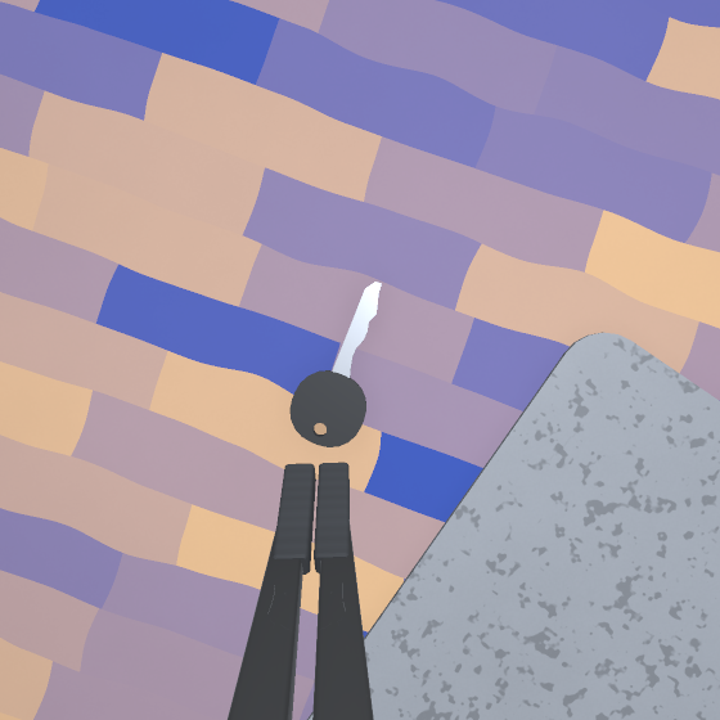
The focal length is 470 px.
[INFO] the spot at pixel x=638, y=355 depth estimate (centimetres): 13.5
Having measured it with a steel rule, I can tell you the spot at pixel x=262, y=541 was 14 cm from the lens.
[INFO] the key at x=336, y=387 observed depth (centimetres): 13.5
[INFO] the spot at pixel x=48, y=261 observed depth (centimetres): 13.8
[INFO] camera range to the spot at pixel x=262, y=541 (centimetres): 14
